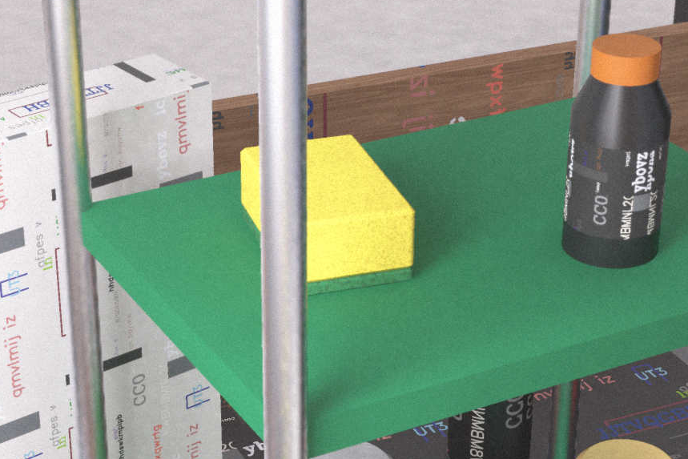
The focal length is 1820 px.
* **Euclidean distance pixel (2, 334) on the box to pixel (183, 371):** 13 cm
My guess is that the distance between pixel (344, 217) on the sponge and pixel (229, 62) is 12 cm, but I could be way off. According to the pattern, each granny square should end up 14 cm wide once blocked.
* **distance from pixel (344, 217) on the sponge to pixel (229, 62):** 321 cm
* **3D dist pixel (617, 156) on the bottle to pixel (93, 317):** 27 cm
